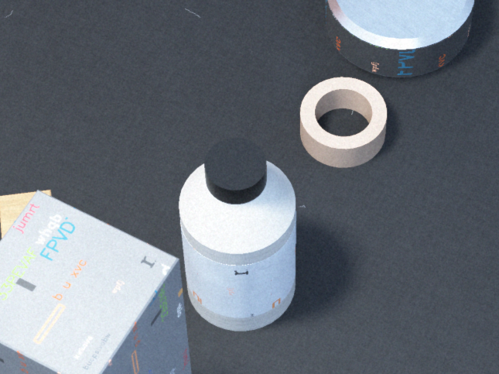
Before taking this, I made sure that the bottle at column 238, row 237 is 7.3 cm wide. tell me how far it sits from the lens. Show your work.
True size = 7.3 cm (given)
Endpoints: (182, 234), (295, 234)
Apparent size = 295 - 182 = 113 px
Focal length ~ 1810 px
Distance = focal length * true size / apparent size = 1810 * 7.3 / 113 = 116.9 cm
